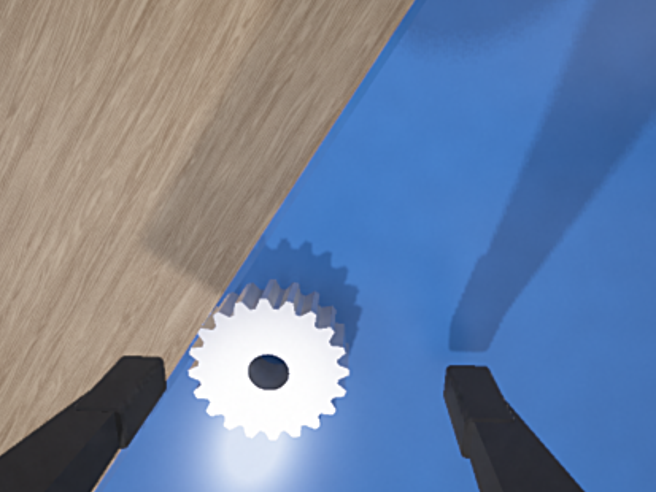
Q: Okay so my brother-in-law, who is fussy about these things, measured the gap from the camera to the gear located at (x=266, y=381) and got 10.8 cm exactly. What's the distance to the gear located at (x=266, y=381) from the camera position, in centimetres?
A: 10.8 cm
